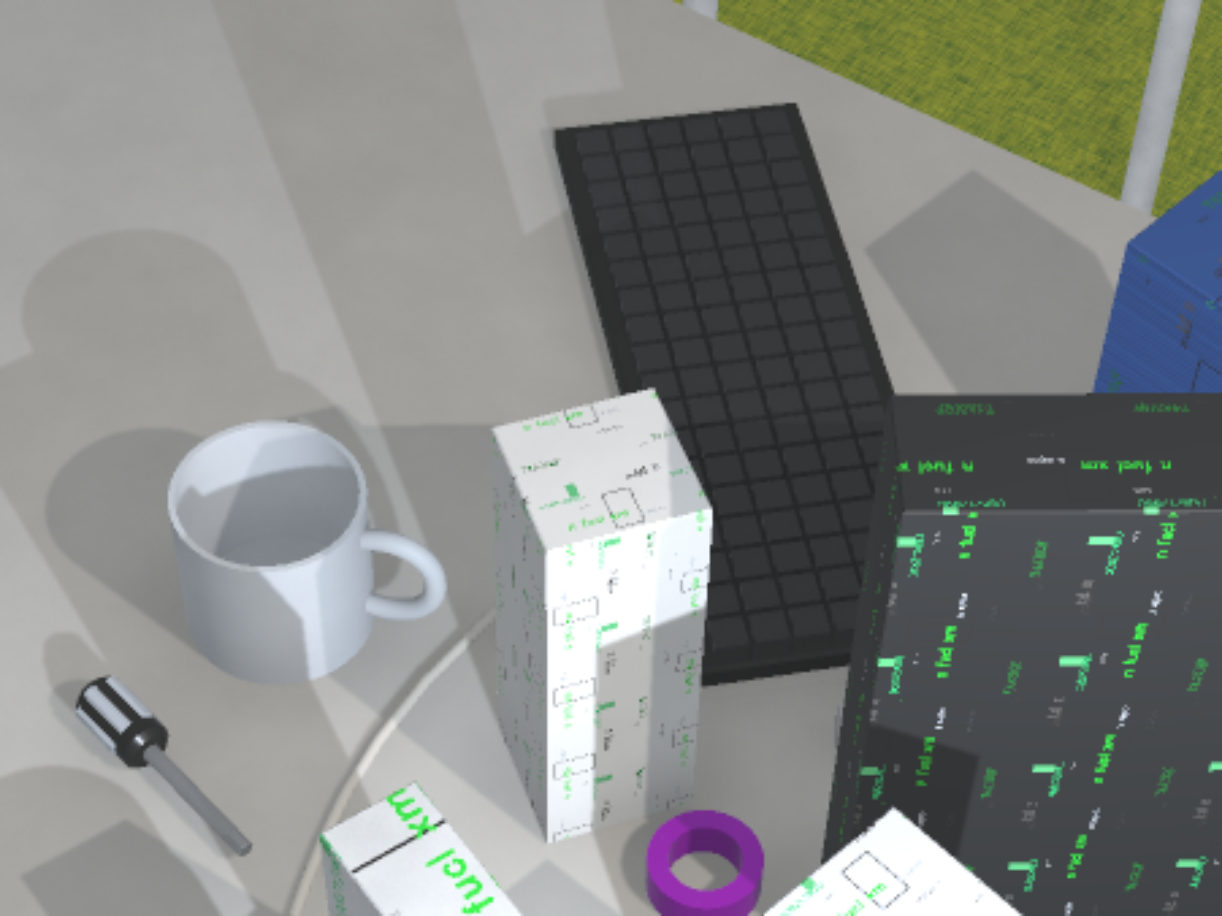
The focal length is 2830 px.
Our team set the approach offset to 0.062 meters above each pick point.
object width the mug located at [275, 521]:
0.1 meters
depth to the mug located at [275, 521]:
1.31 meters
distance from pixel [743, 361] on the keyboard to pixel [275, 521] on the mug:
0.24 meters
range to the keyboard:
1.38 meters
